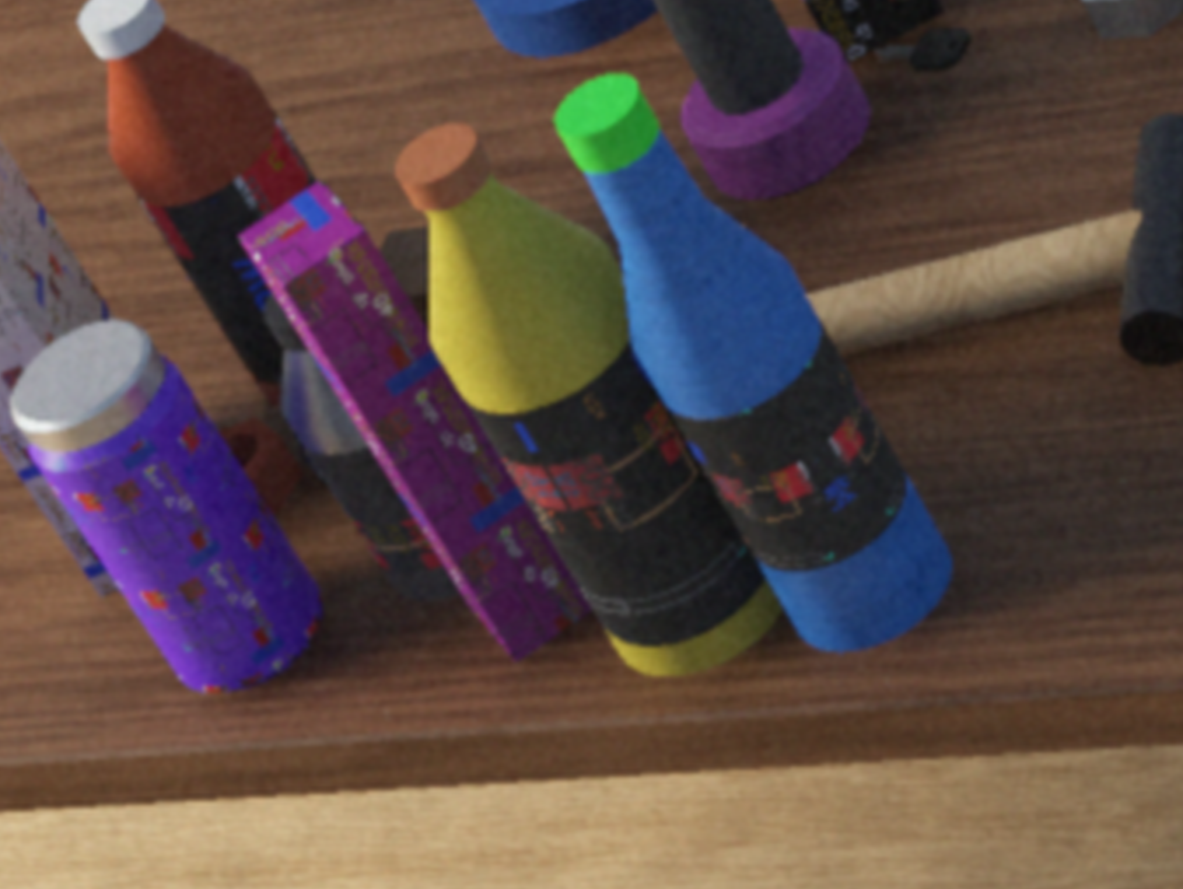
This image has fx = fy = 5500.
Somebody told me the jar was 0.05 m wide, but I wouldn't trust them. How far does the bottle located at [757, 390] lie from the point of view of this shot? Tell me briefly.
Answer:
The camera sees the bottle located at [757, 390] at a depth of 1.85 m.
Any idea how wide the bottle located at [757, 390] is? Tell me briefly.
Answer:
The width across the bottle located at [757, 390] works out to 0.06 m.
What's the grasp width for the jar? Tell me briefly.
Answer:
The physical width of the jar comes out to 0.06 m.
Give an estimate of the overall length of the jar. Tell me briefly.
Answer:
The true length of the jar, not its pixel size, is 0.15 m.
